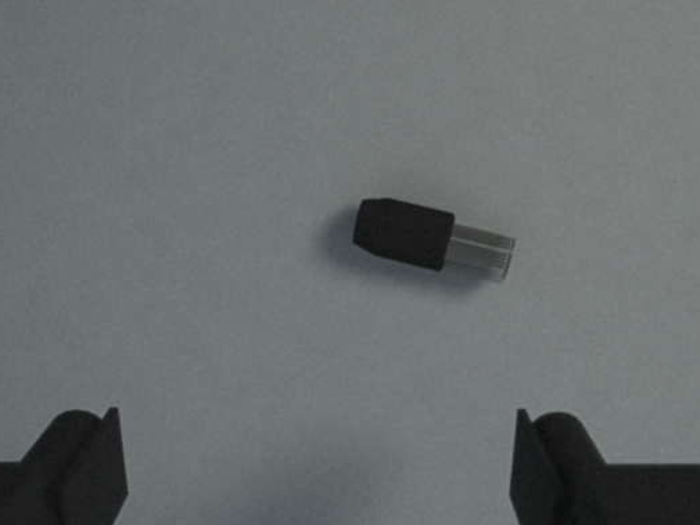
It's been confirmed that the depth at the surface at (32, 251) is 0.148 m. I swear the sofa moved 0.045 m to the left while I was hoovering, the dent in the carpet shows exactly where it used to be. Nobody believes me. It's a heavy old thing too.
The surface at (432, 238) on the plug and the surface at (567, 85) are 0.034 m apart.
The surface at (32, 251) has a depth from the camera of 0.148 m.
